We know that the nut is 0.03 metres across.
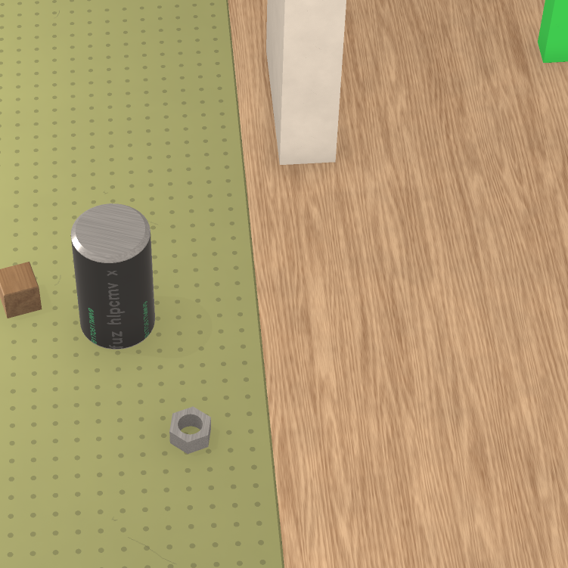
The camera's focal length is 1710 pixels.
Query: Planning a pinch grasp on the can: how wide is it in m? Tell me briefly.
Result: 0.06 metres
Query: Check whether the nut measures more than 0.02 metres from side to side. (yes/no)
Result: yes
